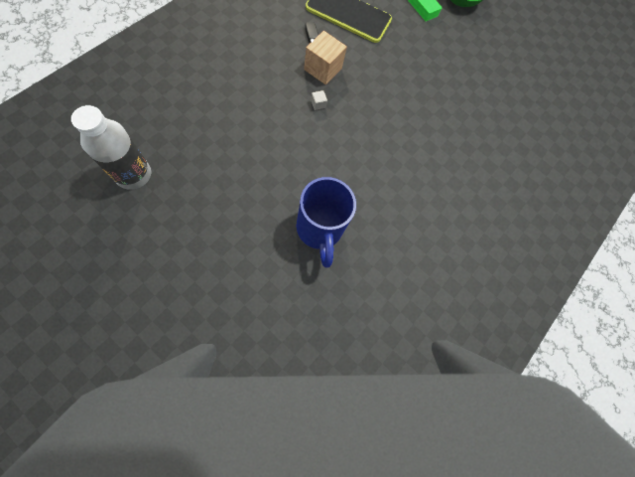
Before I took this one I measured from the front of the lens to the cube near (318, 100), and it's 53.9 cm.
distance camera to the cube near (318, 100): 53.9 cm
